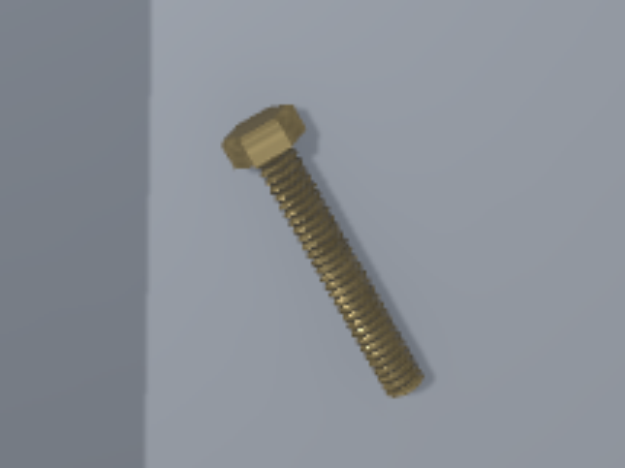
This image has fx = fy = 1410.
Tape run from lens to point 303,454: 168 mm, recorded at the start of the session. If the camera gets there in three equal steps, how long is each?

56 mm

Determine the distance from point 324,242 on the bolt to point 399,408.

25 mm

